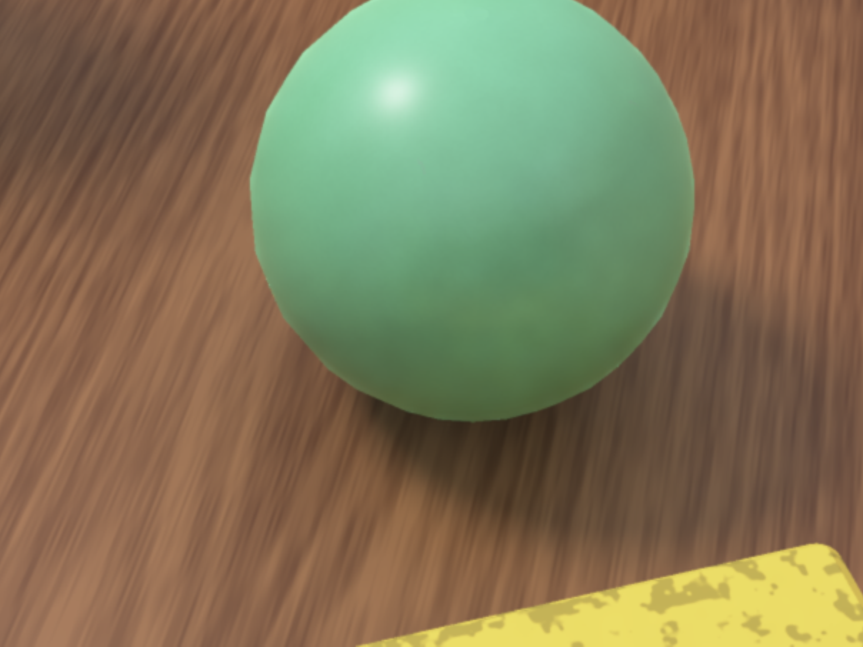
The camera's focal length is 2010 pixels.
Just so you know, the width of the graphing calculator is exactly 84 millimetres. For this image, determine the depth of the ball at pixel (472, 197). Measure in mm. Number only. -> 271
